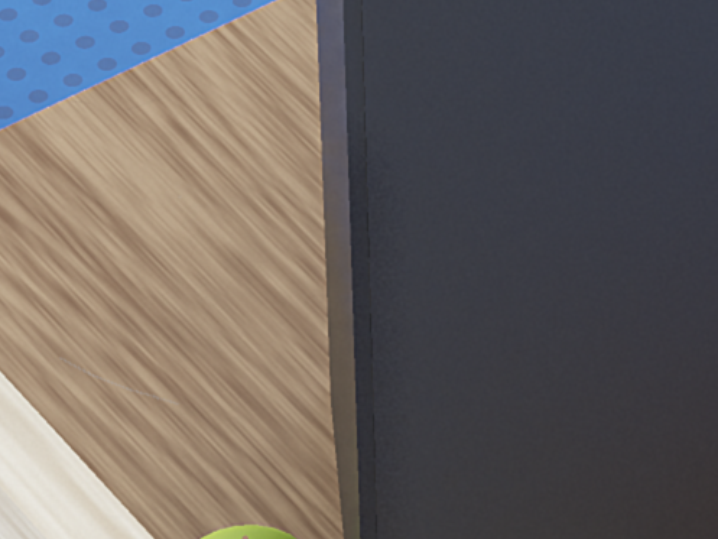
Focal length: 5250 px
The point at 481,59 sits 1.66 m from the camera.
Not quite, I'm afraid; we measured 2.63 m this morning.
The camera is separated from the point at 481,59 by 2.63 m.
